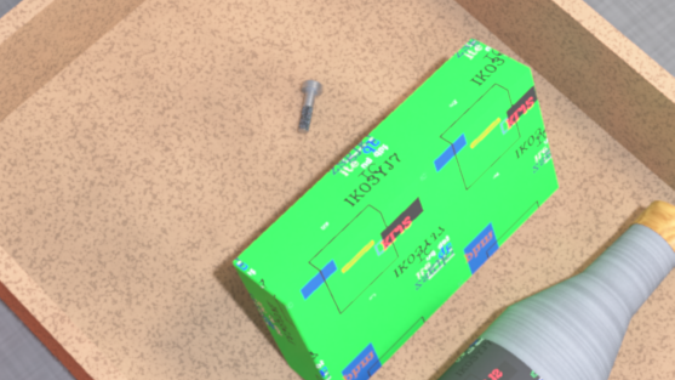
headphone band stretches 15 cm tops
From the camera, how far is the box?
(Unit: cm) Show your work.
Real size ≈ 17.1 cm
Edges: (278, 343), (533, 87)
Apparent size = √((533 - 278)² + (343 - 87)²) = 361 px
Focal length ≈ 1390 px
Distance from the camera = focal length × real size / apparent size = 1390 × 17.1 / 361 = 65.8 cm
